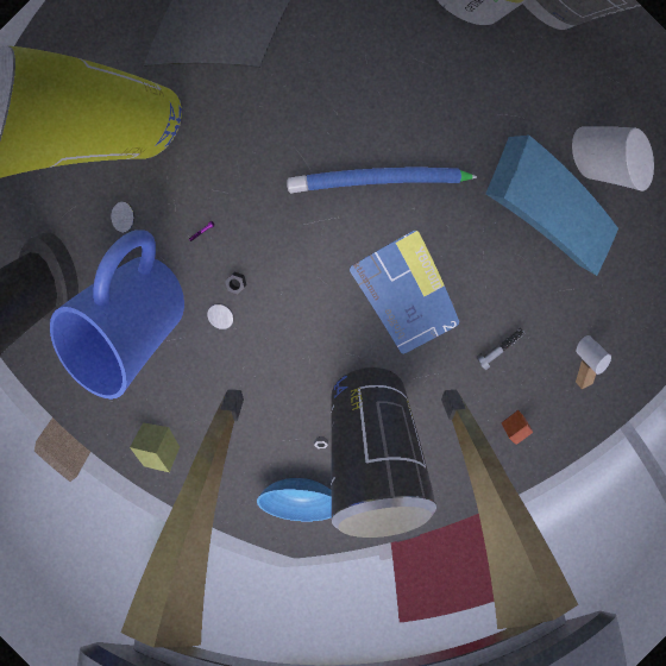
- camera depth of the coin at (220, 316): 20.2 centimetres
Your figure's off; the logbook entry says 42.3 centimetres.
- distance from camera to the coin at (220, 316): 42.3 centimetres
